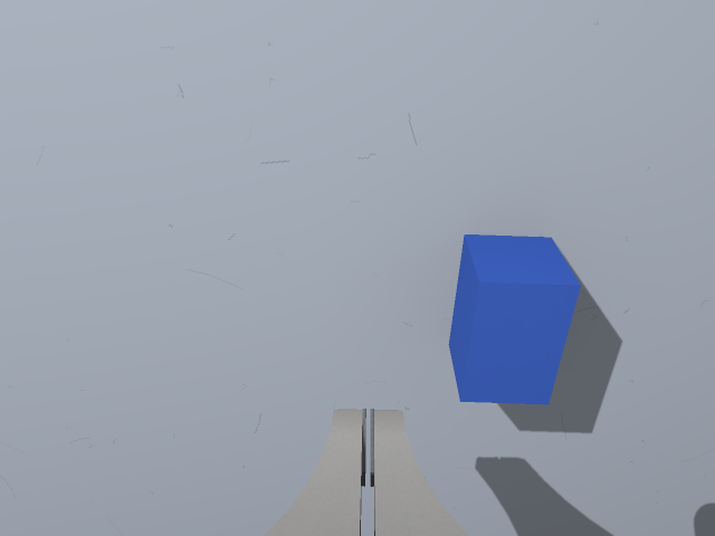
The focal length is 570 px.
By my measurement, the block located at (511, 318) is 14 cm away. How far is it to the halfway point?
7 cm

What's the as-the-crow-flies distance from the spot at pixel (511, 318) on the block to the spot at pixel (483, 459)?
8.3 cm

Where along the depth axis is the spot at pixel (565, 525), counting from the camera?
21.9 cm

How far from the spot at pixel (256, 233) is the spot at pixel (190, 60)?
4.7 cm

